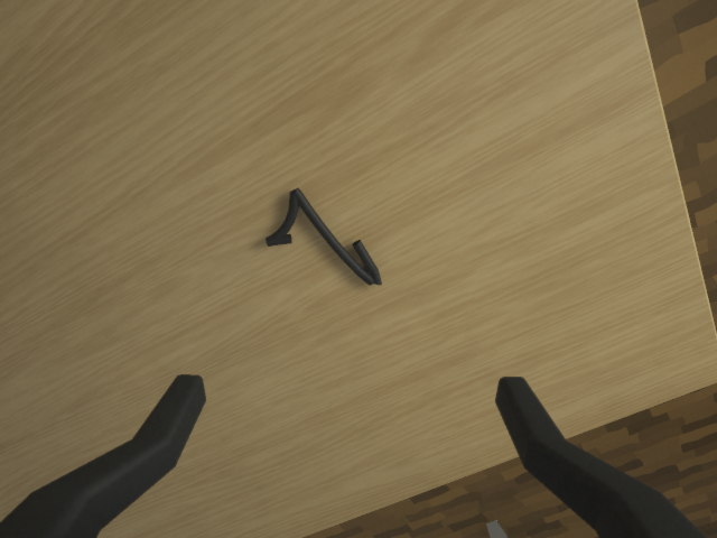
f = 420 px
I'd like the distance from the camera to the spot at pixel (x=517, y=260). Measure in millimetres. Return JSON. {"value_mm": 239}
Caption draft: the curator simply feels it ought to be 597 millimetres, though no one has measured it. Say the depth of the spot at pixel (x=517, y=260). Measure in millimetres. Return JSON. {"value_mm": 239}
